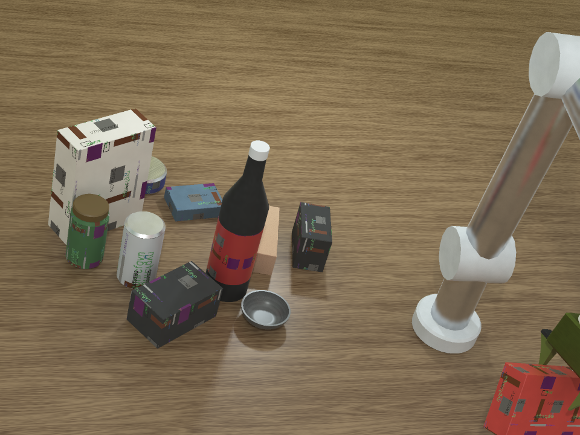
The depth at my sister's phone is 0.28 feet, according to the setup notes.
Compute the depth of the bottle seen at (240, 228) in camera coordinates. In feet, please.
5.5 feet
